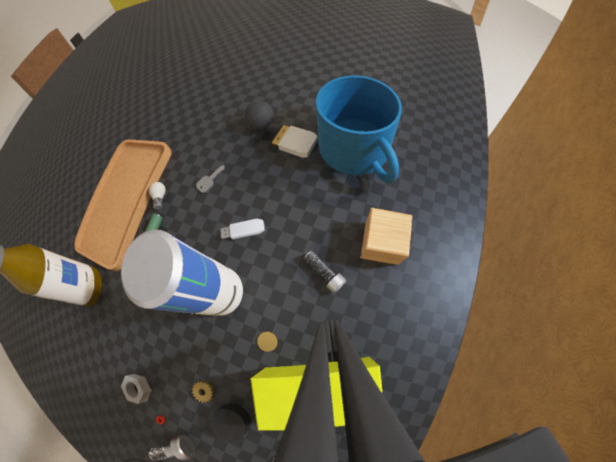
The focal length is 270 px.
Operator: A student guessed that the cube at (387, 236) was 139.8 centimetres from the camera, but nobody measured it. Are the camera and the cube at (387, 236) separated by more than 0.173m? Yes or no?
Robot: yes
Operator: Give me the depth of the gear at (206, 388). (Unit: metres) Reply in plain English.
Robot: Its depth is about 0.234m.
